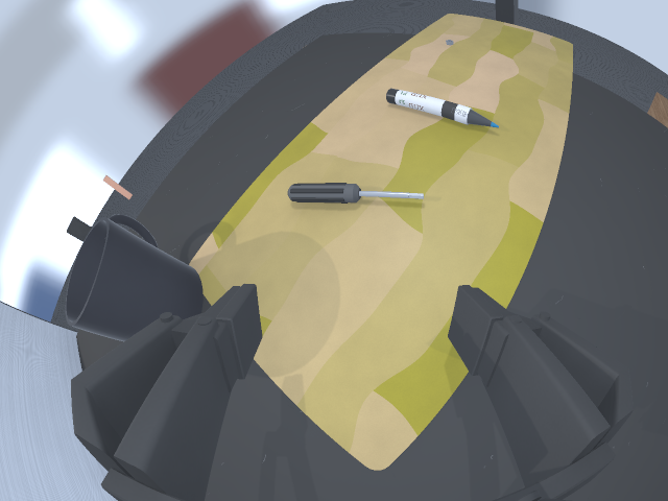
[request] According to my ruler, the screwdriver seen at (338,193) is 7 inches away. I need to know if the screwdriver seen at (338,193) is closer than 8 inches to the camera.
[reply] Yes.
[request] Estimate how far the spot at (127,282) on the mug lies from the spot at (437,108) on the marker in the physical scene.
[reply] I get 10 inches.
